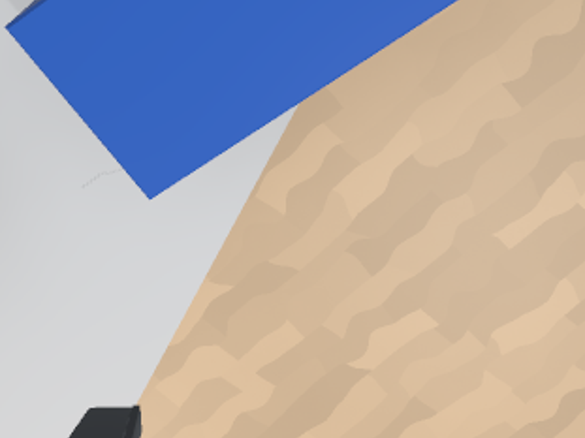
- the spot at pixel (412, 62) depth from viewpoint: 24 centimetres
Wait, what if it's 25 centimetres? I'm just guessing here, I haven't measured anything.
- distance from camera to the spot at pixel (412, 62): 24 centimetres
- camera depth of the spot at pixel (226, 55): 20 centimetres
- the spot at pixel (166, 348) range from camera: 28 centimetres
